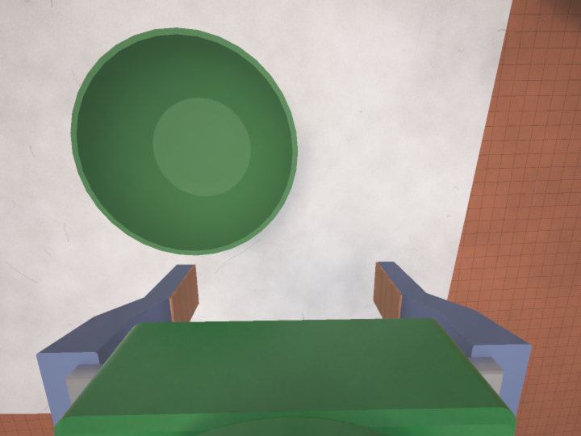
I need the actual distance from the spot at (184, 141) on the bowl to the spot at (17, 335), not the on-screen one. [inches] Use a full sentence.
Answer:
The distance from the spot at (184, 141) on the bowl to the spot at (17, 335) is 8 inches.
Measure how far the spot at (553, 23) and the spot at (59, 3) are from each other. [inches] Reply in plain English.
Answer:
Straight-line distance, the spot at (553, 23) to the spot at (59, 3): 12.4 inches.
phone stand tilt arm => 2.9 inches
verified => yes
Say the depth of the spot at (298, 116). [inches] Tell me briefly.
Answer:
The depth of the spot at (298, 116) is 8.2 inches.
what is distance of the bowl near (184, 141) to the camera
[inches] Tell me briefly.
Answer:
The bowl near (184, 141) sits 8.1 inches from the camera.
